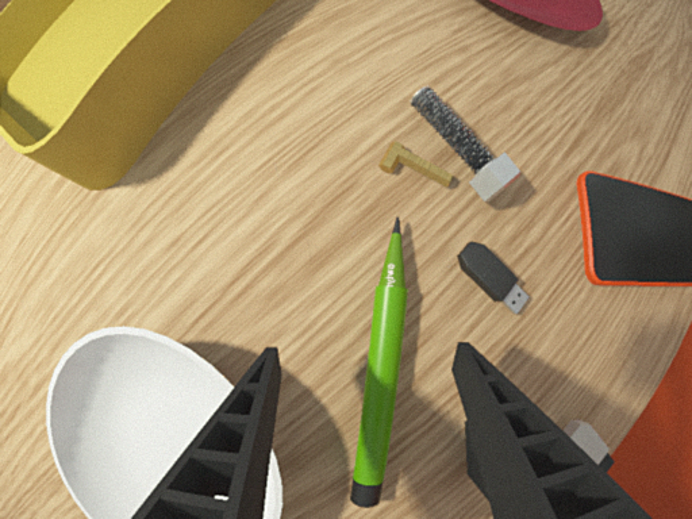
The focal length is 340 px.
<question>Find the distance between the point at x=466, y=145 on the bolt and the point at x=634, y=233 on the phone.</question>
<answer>In the real scene, the point at x=466, y=145 on the bolt and the point at x=634, y=233 on the phone are separated by 13.5 centimetres, point to point.</answer>
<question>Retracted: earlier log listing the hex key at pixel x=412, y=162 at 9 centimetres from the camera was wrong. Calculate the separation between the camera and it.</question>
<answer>The depth of the hex key at pixel x=412, y=162 is 17 centimetres.</answer>
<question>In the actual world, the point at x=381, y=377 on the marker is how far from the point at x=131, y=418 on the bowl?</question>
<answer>A straight line from the point at x=381, y=377 on the marker to the point at x=131, y=418 on the bowl would be 14.2 centimetres long.</answer>
